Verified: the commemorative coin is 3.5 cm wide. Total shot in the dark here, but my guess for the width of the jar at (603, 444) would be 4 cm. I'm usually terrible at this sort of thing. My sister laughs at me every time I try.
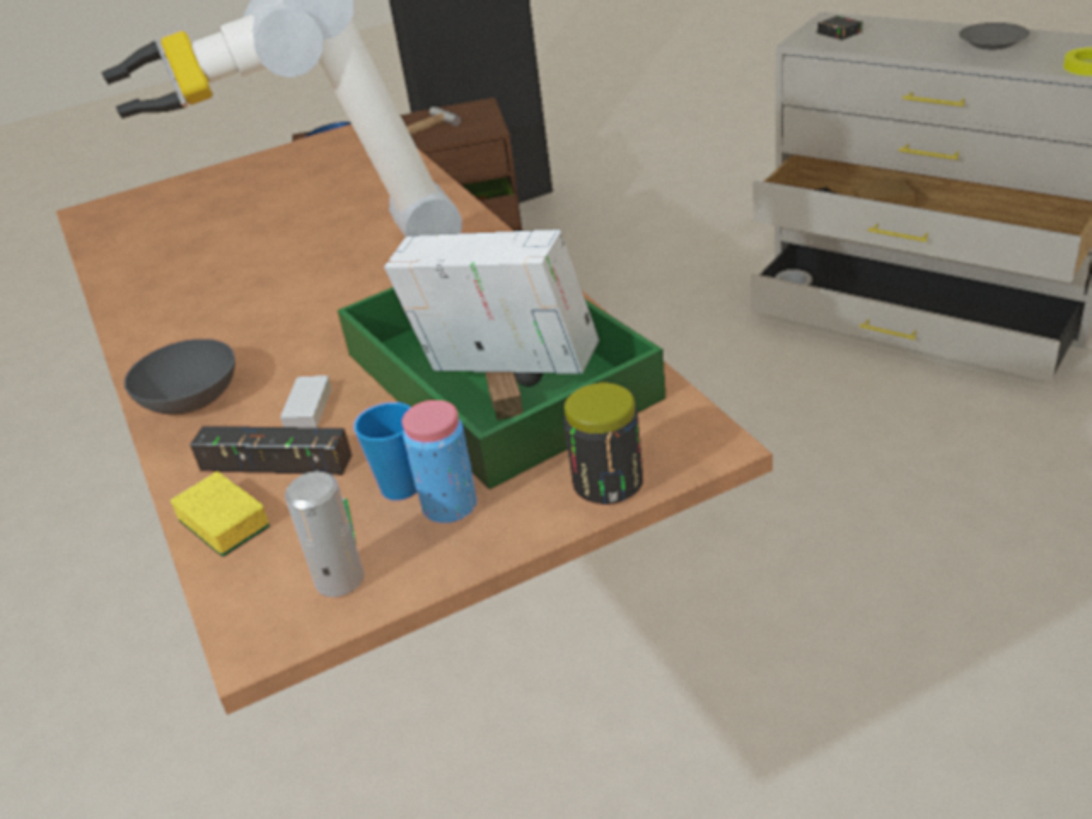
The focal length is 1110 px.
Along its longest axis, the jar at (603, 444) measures 13 cm.
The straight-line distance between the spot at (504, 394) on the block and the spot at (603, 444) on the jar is 23 cm.
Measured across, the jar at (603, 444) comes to 8 cm.
